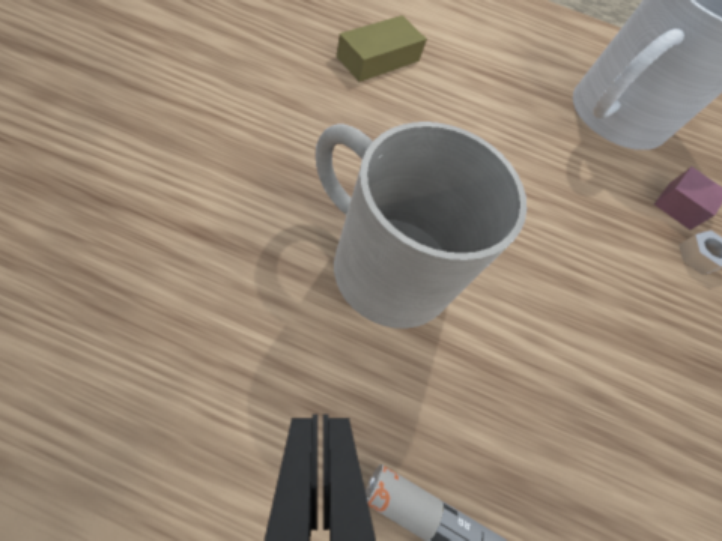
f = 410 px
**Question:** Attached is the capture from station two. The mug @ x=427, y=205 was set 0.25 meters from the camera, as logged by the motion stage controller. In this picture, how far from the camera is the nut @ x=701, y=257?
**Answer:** Roughly 0.296 meters.

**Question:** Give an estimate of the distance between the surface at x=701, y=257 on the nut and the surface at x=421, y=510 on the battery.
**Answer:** Roughly 0.258 meters.

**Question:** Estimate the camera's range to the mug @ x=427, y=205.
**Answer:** 0.25 meters.

